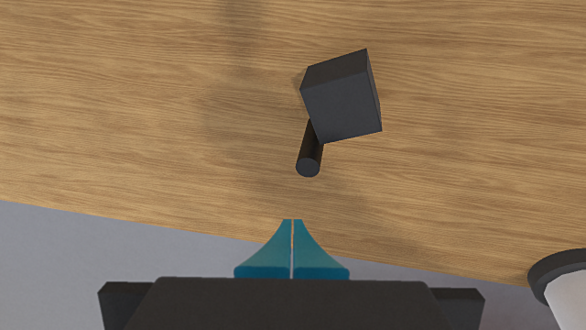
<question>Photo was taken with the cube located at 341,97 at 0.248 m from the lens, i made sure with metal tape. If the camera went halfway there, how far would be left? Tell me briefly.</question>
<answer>That would be 0.124 m.</answer>
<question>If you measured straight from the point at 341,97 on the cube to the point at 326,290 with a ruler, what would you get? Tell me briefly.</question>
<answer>Straight line: 0.182 m.</answer>
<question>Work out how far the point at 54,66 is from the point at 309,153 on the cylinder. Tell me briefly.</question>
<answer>Straight line: 0.293 m.</answer>
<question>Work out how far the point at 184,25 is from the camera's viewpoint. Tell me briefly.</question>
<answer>The depth is 0.29 m.</answer>
